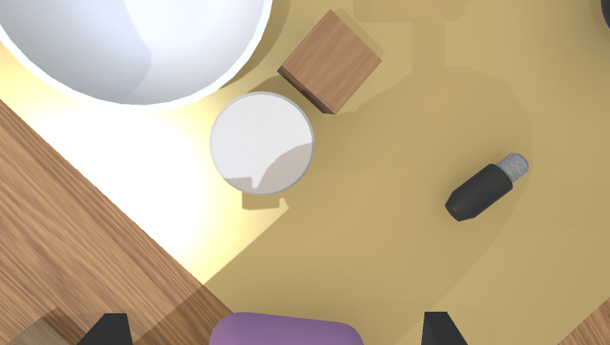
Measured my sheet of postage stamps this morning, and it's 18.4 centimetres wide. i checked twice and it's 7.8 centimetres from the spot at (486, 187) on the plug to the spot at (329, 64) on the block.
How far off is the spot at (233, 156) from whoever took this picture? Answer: 12.1 centimetres
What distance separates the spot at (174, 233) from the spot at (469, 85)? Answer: 12.7 centimetres
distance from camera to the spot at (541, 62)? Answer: 16.2 centimetres
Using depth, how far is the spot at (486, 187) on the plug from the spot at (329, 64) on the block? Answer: 7.8 centimetres
